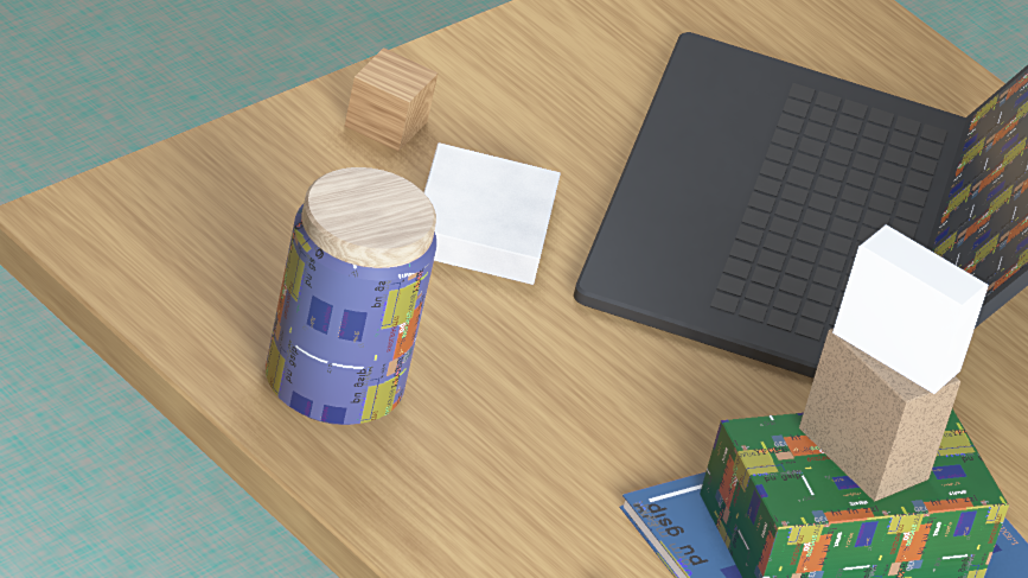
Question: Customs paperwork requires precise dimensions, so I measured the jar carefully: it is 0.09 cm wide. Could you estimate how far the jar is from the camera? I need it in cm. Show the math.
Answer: 0.09 cm can't be right, so I'll go by the picture.
True span ≈ 8.5 cm
Endpoints: (282, 282), (421, 310)
Span in the image = √((421 - 282)² + (310 - 282)²) = 142 px
Focal length ≈ 4350 px
Depth = focal length × true span / span in the image = 4350 × 8.5 / 142 = 260.4 cm
